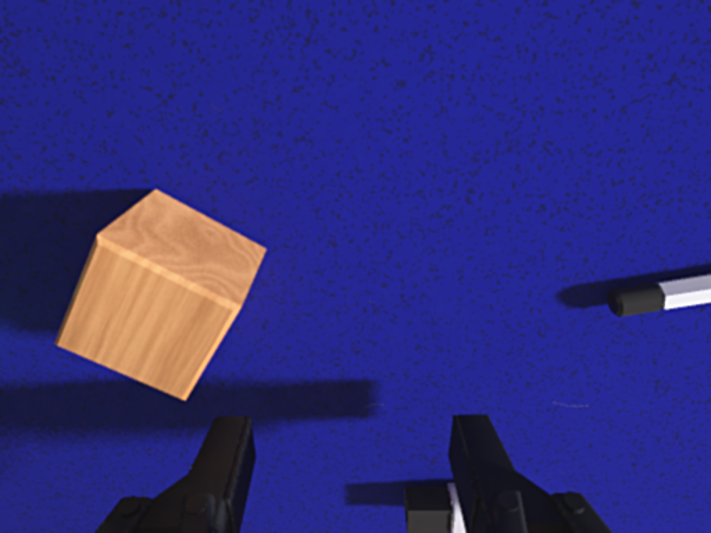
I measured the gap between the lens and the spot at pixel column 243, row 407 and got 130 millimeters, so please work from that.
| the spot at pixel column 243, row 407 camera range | 130 millimeters. |
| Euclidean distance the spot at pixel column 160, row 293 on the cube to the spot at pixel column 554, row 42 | 87 millimeters. |
